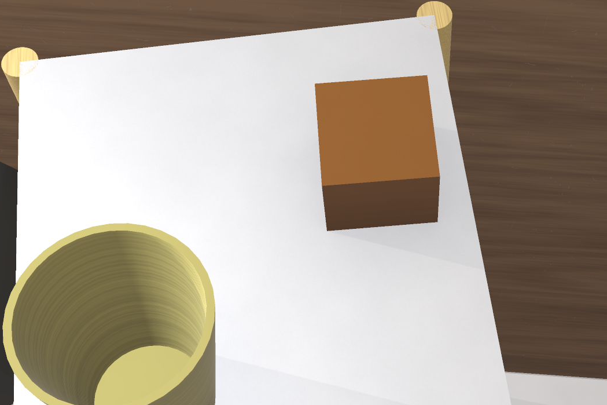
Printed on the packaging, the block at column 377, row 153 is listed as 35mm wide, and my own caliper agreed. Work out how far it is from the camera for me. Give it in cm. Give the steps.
Physical size ≈ 3.5 cm, as given
Edges: (320, 157), (436, 148)
Apparent size = √((436 - 320)² + (157 - 148)²) = 116 px
Focal length ≈ 1200 px
Distance = focal length · physical size / apparent size = 1200 · 3.5 / 116 = 36.2 cm
